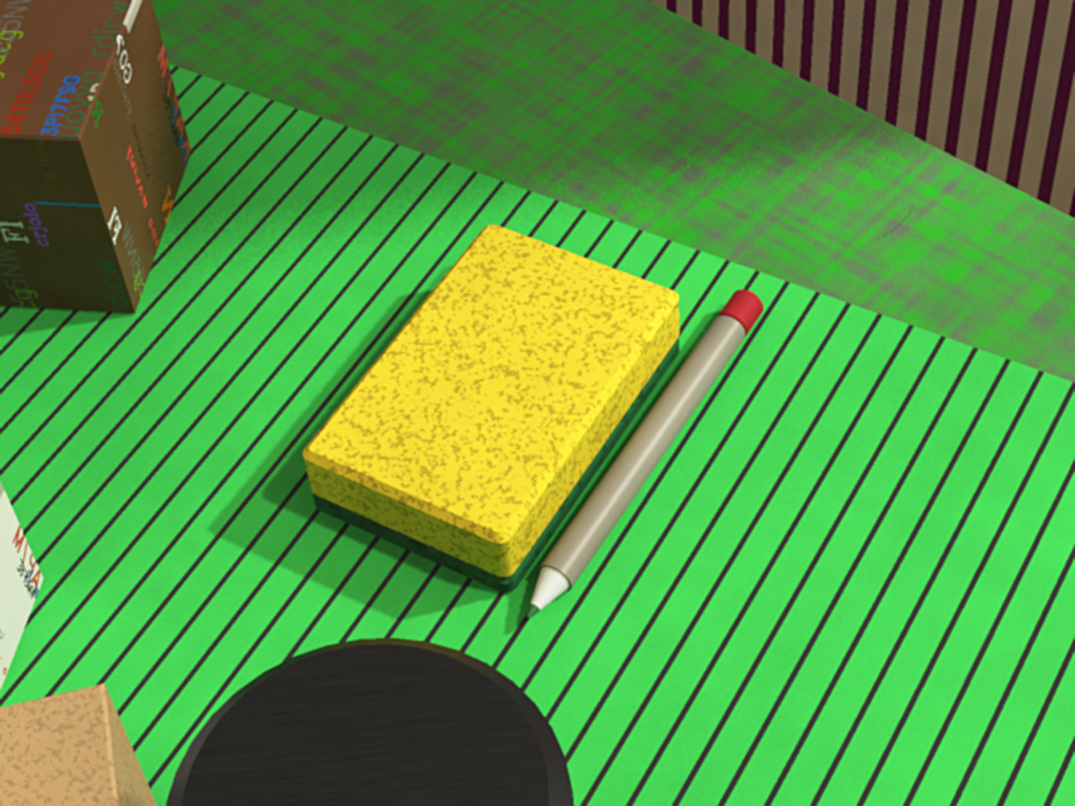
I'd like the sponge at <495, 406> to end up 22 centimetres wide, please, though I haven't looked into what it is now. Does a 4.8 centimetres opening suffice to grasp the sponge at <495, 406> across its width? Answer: no
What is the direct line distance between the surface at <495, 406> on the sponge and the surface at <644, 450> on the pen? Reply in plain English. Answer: I get 4.2 centimetres.
